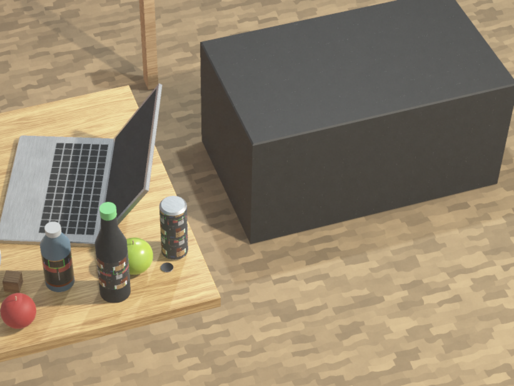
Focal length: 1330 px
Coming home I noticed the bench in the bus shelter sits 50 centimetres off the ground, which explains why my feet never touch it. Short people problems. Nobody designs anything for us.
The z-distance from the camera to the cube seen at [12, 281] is 256 centimetres.
